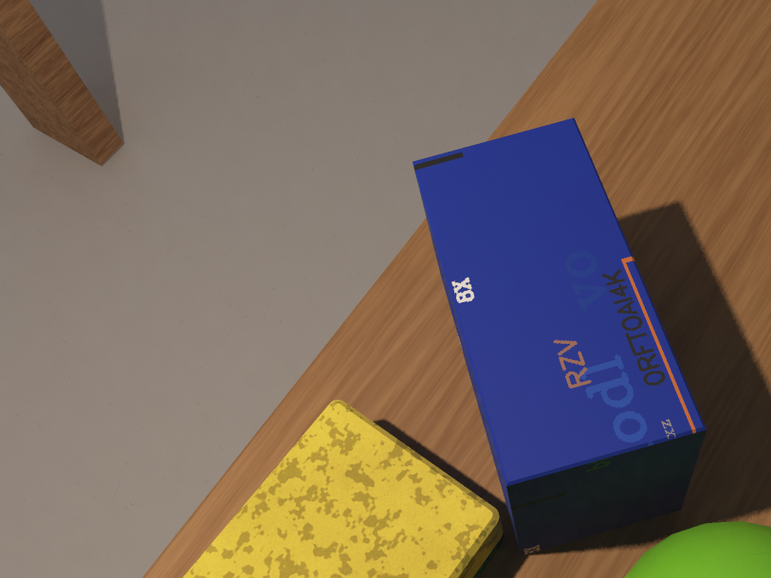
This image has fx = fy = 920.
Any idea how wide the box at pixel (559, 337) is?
It measures about 59 mm.
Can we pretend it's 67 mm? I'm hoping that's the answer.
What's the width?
Around 59 mm, I'd say.
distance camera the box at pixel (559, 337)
Depth: 277 mm.
